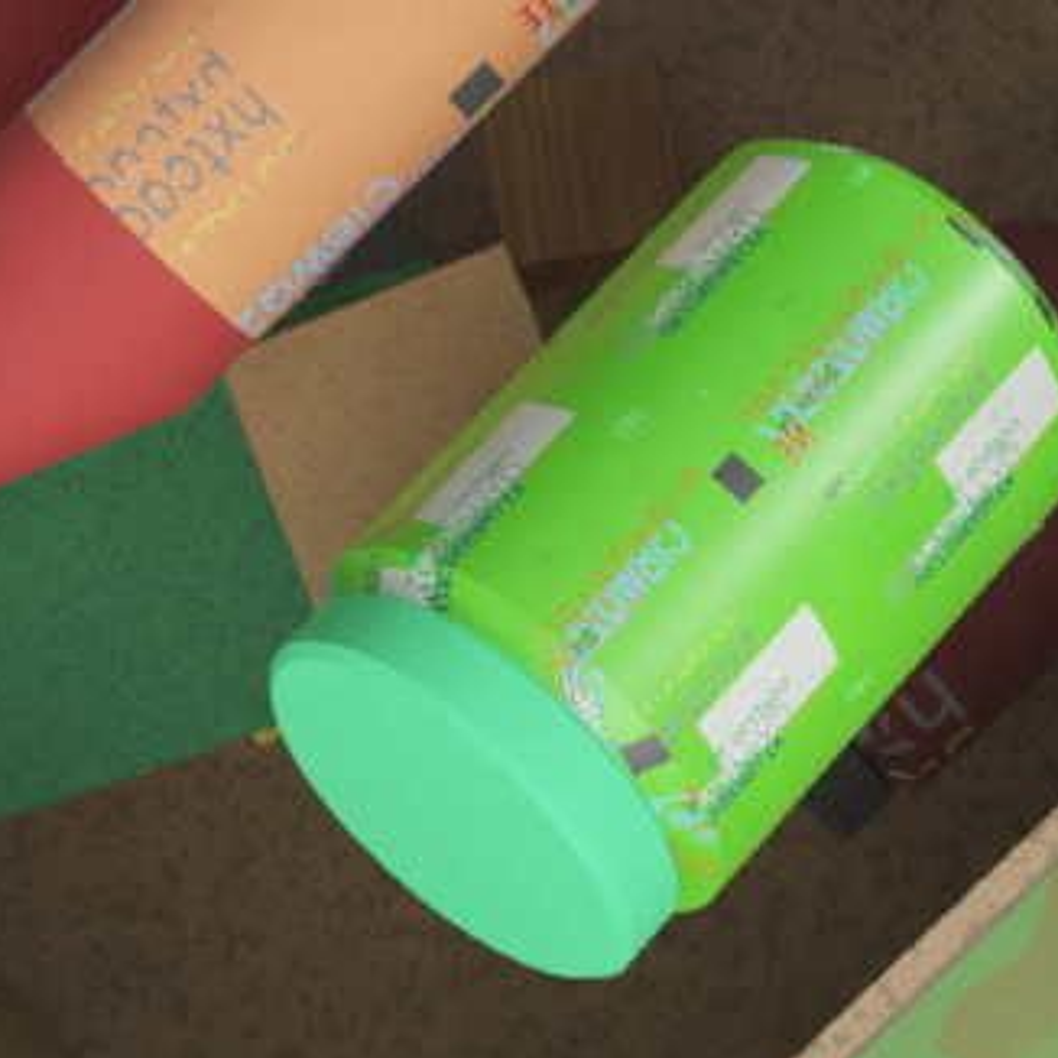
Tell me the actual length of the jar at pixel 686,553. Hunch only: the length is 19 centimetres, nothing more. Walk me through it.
Distance from the camera ~ 73.8 cm
Opposite edges: (398, 874), (971, 219)
Span in the image = sqrt((971 - 398)**2 + (874 - 219)**2) = 870 px
Focal length ~ 4610 px
True span = distance from the camera * span in the image / focal length = 73.8 * 870 / 4610 = 13.9 cm
